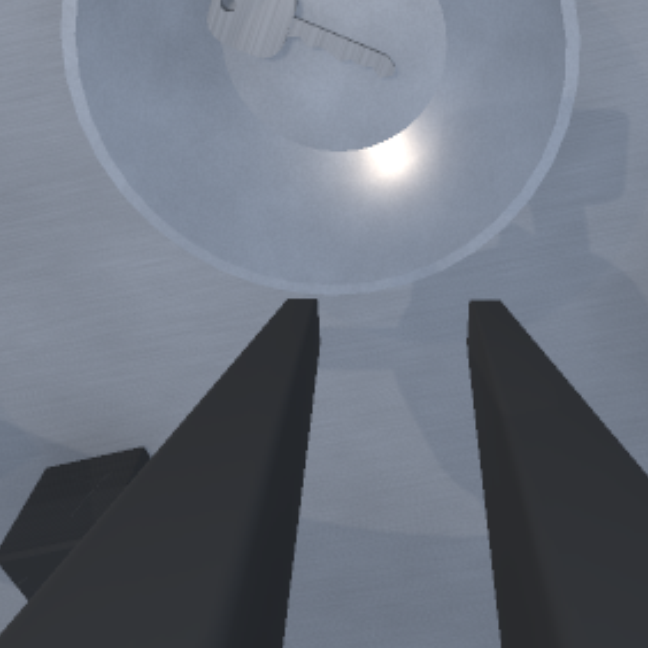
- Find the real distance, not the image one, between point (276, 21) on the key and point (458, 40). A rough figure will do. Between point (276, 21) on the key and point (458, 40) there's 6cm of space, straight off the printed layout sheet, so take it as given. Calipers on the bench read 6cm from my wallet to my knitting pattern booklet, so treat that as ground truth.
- 6cm
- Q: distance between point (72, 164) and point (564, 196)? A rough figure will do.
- approx. 19cm
